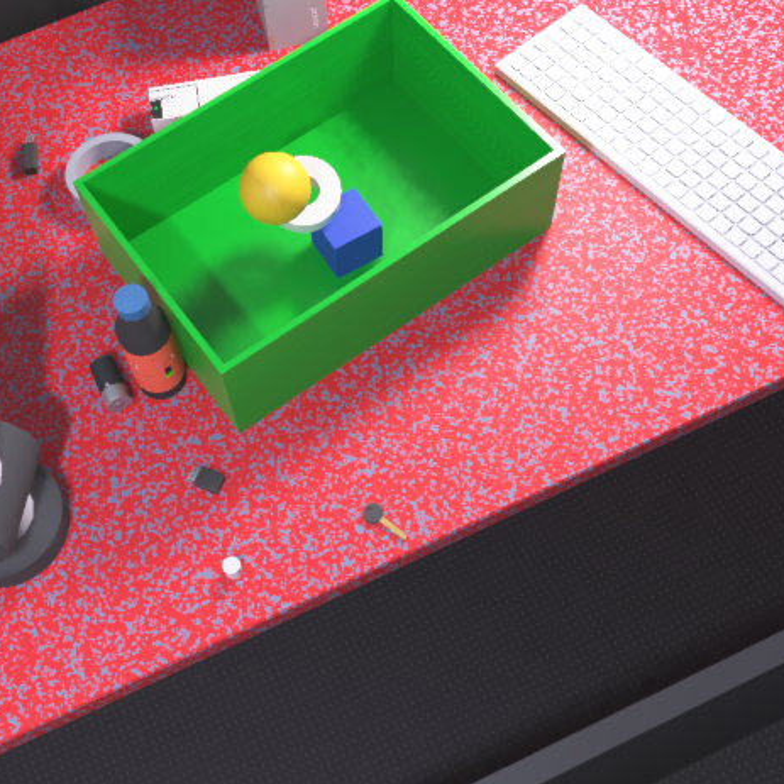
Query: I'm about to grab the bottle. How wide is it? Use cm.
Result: 4.5 centimeters.
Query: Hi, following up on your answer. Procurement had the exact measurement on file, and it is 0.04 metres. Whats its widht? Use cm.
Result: 4 centimeters.
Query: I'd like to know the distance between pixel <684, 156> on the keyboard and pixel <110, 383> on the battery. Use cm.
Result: 54.7 centimeters.
